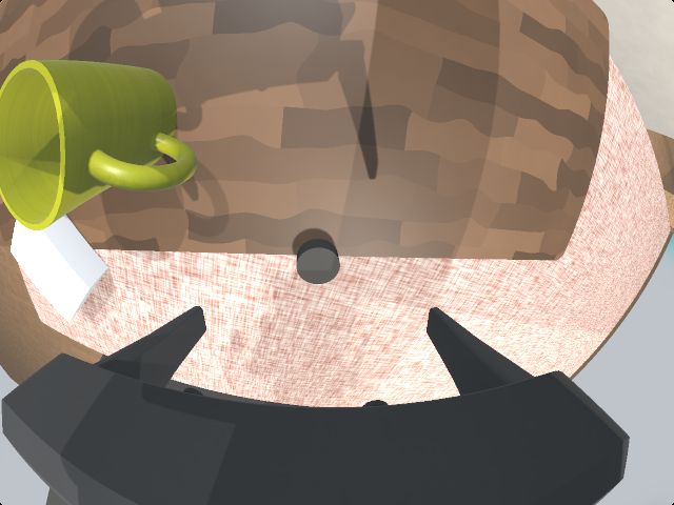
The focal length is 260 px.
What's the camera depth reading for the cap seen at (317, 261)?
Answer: 17 centimeters
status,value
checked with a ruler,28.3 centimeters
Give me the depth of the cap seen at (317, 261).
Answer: 28.3 centimeters
